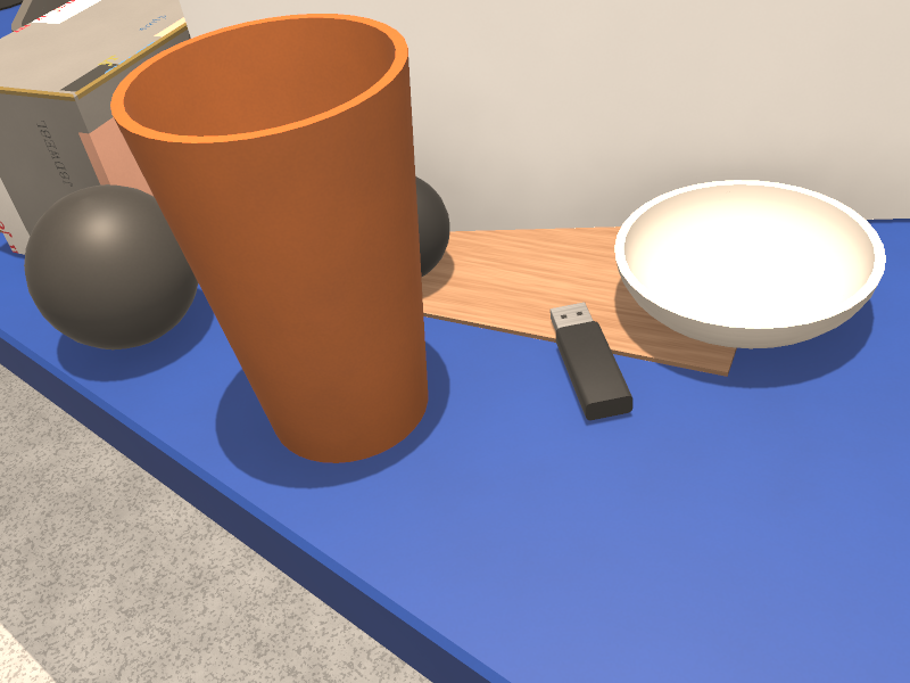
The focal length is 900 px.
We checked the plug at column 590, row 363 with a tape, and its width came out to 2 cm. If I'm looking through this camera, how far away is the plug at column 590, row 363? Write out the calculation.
Physical size ≈ 2.0 cm (given)
Opposite edges: (566, 370), (611, 352)
Size in the image = sqrt((611 - 566)^2 + (370 - 352)^2) = 48 px
Distance from the camera = focal length * physical size / size in the image = 900 * 2.0 / 48 = 37.5 cm
